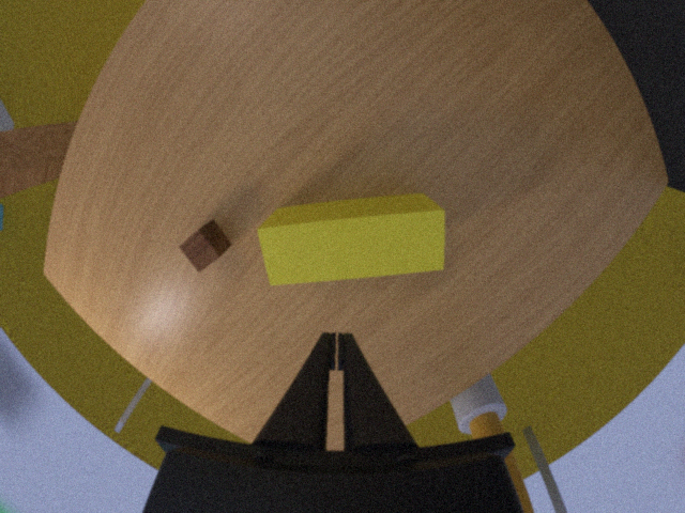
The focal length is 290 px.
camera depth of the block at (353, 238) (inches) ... 8.6
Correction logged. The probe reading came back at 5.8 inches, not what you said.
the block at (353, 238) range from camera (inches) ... 5.8
